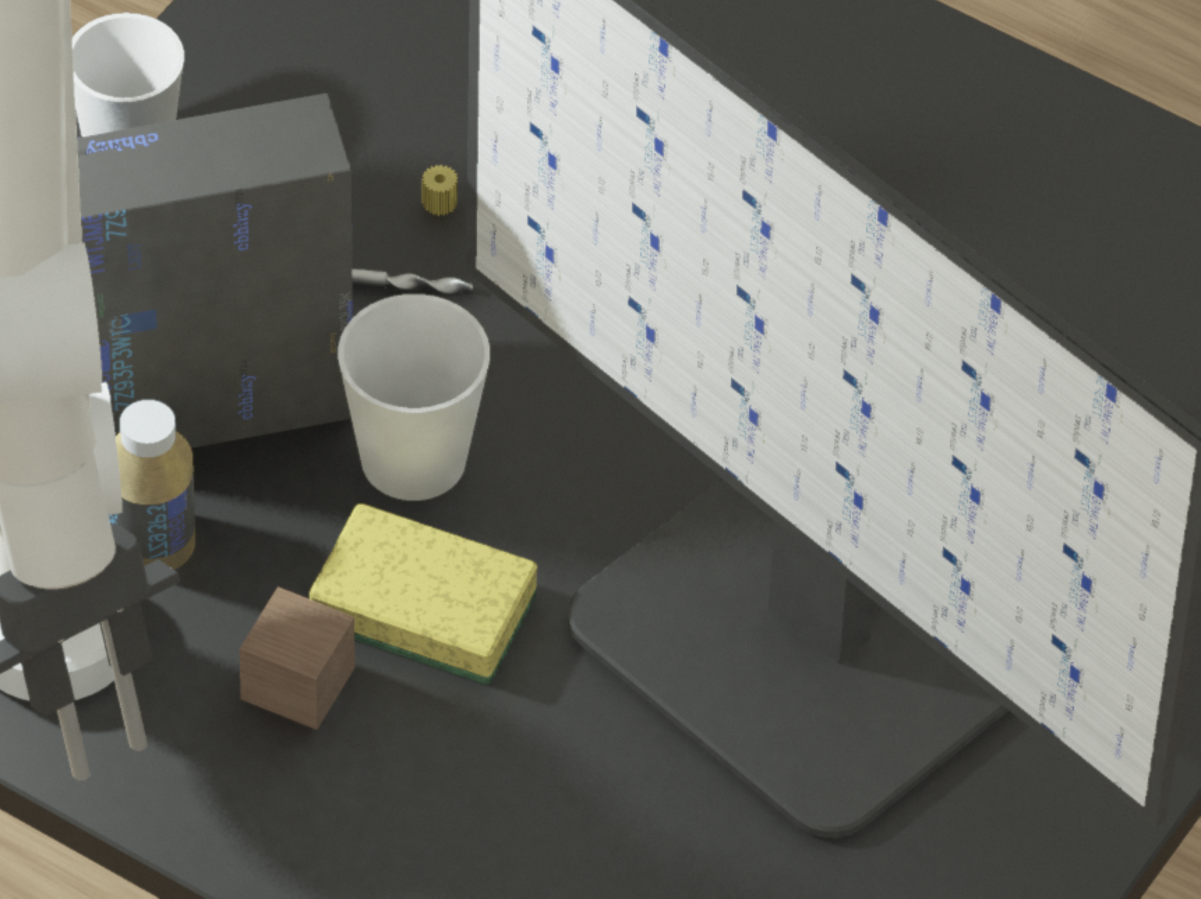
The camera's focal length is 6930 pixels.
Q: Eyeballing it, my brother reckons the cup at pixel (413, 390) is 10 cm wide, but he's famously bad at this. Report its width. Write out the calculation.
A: Distance from the camera: about 385.2 cm
Edge pixels: (348, 397), (480, 397)
Size in pixels = 480 - 348 = 132 px
Actual size = distance from the camera * size in pixels / focal length = 385.2 * 132 / 6930 = 7.3 cm
